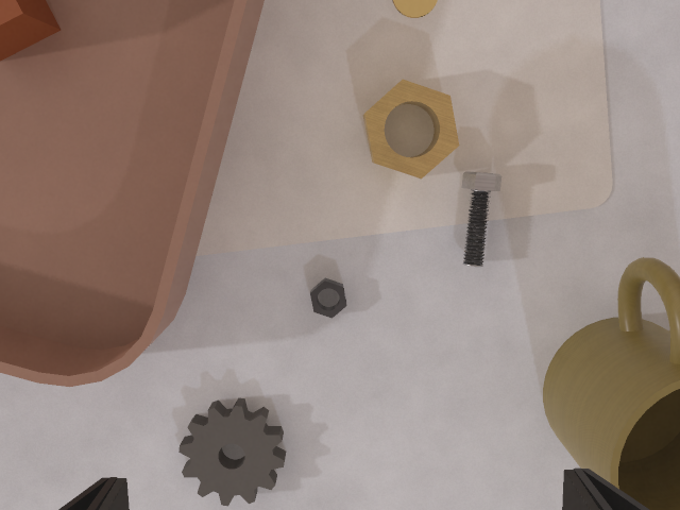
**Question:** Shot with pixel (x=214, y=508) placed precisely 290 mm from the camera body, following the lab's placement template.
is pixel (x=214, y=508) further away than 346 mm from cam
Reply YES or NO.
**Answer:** NO

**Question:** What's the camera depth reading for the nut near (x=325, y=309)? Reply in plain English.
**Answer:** Depth: 273 mm.

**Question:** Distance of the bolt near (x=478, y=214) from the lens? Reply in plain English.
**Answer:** 264 mm from the camera.

